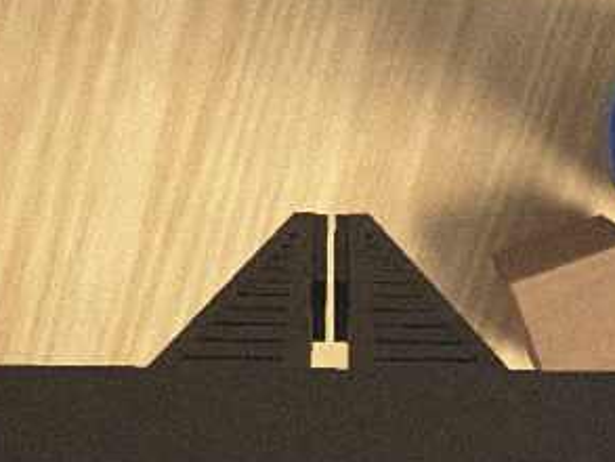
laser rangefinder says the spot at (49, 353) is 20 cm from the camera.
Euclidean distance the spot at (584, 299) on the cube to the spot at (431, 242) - 3.9 cm
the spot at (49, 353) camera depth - 20 cm
